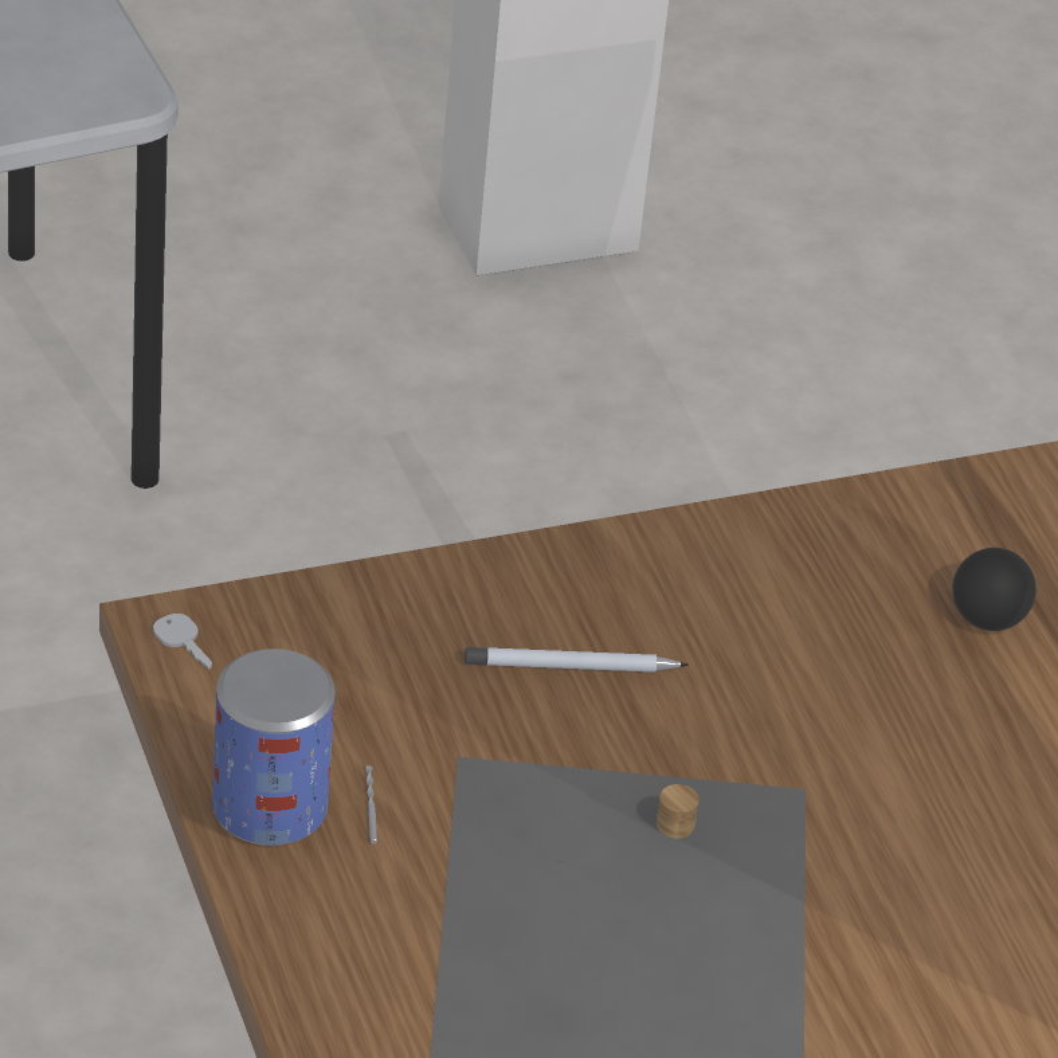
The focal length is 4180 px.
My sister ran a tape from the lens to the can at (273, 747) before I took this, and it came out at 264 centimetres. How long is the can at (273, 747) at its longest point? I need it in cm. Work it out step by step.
Distance ≈ 264.0 cm, as given
Edge pixels: (266, 845), (278, 649)
Apparent size = sqrt((278 - 266)^2 + (845 - 649)^2) = 196 px
Physical size = distance * apparent size / focal length = 264.0 * 196 / 4180 = 12.4 cm
